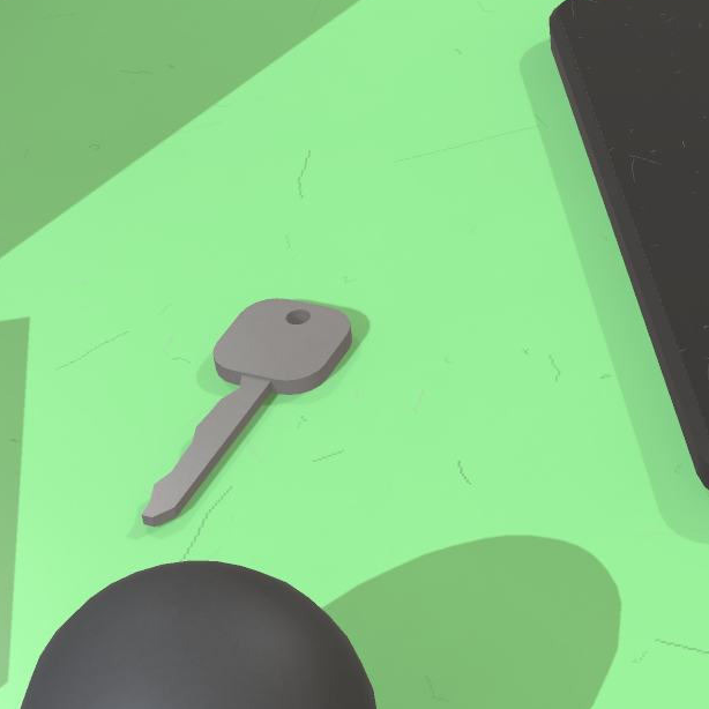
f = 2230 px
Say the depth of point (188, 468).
0.333m.
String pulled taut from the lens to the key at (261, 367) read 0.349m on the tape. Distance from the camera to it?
0.349m.
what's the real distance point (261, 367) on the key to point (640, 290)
0.06m.
